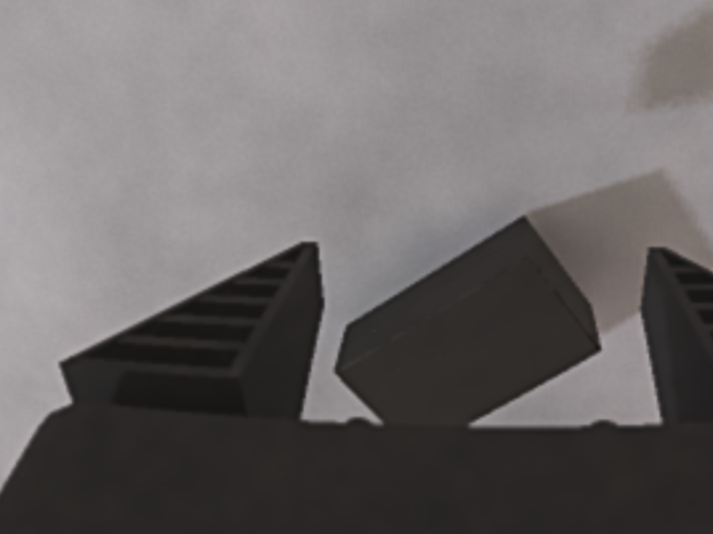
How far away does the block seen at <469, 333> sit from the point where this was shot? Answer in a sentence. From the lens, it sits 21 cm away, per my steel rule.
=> The depth of the block seen at <469, 333> is 21 cm.
